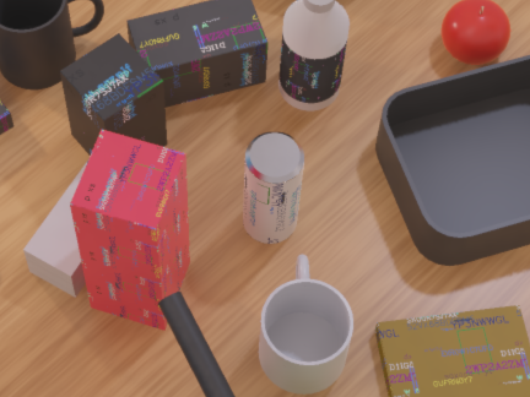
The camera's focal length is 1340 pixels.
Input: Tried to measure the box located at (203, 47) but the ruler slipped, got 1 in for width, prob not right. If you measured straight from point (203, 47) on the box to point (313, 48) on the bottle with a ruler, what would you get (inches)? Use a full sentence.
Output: Measured in 3D, the distance from point (203, 47) on the box to point (313, 48) on the bottle is 4.6 in.
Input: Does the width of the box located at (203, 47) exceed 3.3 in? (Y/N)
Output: Y
